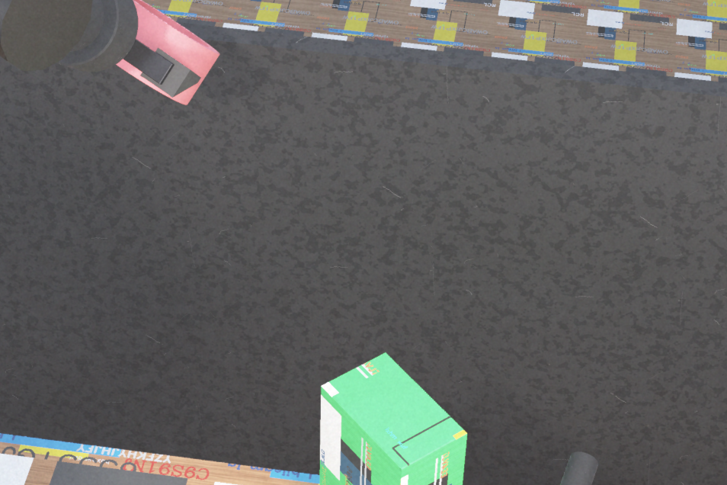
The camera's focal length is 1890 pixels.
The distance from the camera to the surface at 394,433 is 1.39 m.
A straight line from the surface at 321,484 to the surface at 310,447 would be 0.48 m long.
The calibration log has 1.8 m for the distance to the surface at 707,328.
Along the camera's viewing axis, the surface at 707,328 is 1.8 m out.
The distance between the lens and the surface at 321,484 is 1.52 m.
